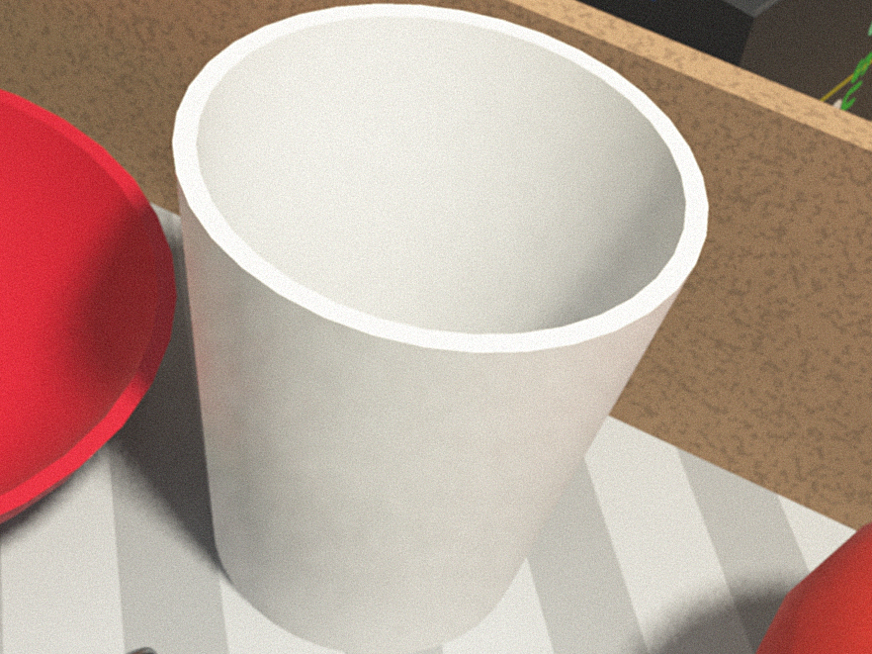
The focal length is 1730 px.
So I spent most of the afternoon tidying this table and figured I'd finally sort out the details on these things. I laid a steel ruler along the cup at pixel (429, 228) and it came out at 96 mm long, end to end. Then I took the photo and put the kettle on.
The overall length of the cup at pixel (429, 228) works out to 96 mm.
